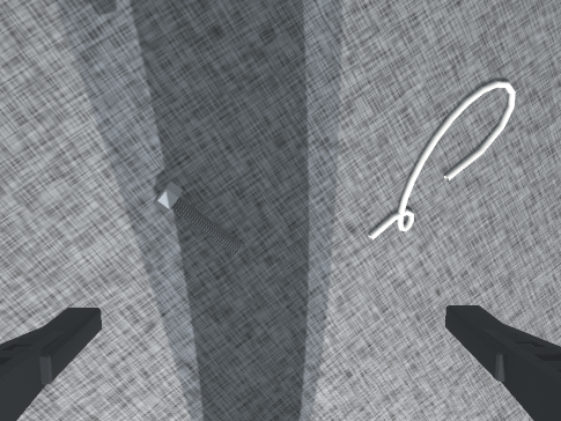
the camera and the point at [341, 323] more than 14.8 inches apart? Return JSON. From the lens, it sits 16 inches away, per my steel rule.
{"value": true}
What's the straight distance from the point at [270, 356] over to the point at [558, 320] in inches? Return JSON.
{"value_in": 13.4}
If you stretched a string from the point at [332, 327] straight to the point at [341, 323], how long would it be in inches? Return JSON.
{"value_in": 0.4}
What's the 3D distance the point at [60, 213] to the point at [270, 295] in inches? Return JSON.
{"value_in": 7.4}
